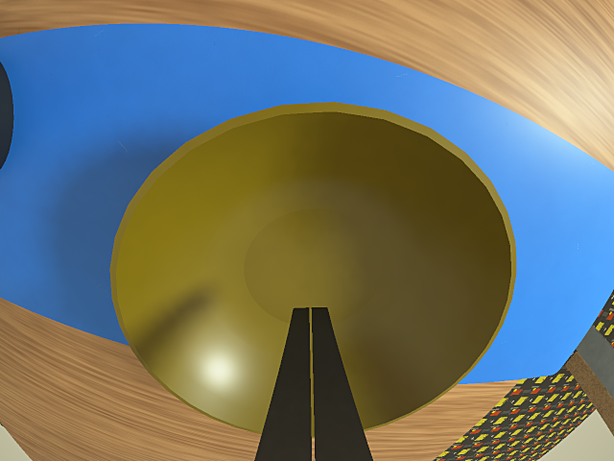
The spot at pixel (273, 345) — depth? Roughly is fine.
19 cm.
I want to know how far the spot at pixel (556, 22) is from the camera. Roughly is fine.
11 cm.
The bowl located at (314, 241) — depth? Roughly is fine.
16 cm.
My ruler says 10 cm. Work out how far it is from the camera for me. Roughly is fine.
10 cm.
